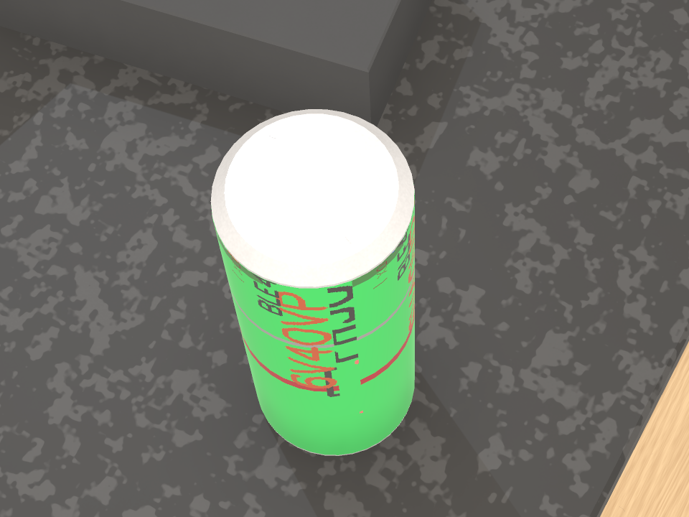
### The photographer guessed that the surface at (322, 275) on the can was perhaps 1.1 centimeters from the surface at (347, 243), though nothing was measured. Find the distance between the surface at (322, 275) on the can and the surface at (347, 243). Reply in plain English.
~1 centimeter

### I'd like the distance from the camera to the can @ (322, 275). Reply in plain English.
Its depth is about 37.2 centimeters.

